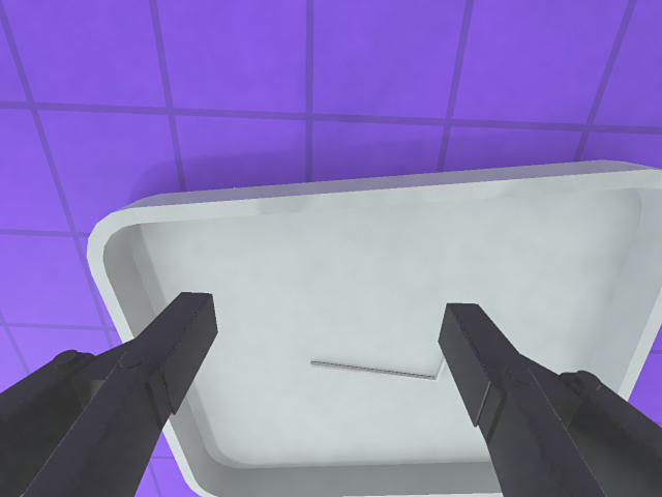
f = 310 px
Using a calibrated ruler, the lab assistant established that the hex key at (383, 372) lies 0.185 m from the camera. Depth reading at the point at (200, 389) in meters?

0.197 m.

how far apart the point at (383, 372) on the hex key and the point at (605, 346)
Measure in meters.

0.122 m.

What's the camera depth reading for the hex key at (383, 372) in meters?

0.185 m.

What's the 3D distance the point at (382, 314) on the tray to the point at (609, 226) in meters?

0.116 m.

